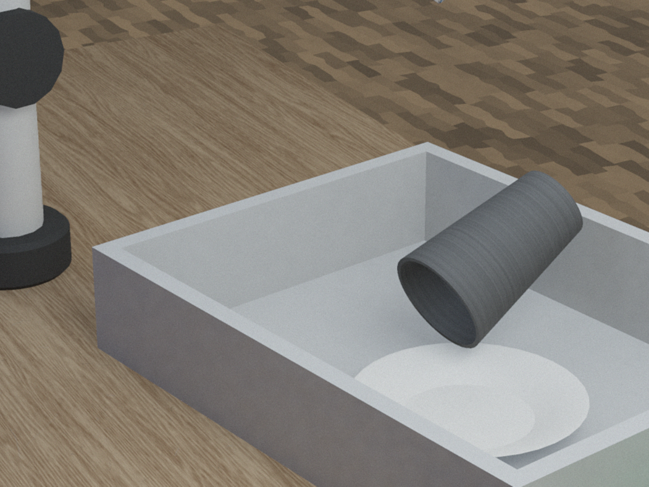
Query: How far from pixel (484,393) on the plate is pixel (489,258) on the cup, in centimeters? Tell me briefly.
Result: Around 8.7 cm, point to point.
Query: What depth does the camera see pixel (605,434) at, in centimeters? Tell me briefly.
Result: Maybe 108.5 cm.
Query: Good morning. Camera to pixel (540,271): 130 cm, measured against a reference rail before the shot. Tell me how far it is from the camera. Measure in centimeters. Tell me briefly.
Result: Depth: 130 cm.
